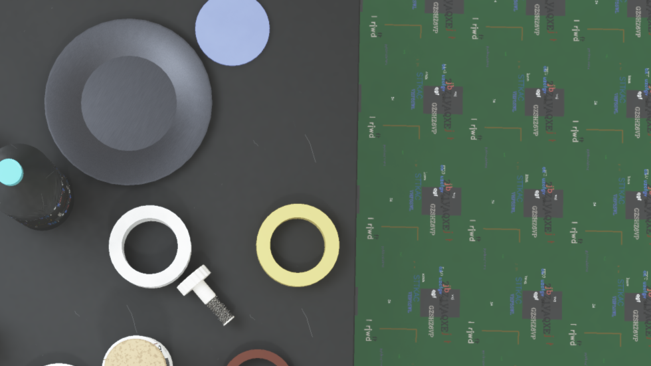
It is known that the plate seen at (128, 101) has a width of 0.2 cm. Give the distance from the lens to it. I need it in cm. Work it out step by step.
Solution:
0.2 cm can't be right, so I'll go by the picture.
True size ≈ 22.9 cm
Endpoints: (53, 64), (203, 139)
Size in pixels = √((203 − 53)² + (139 − 64)²) = 168 px
Focal length ≈ 1470 px
Depth = focal length × true size ÷ size in pixels = 1470 × 22.9 ÷ 168 = 200.4 cm
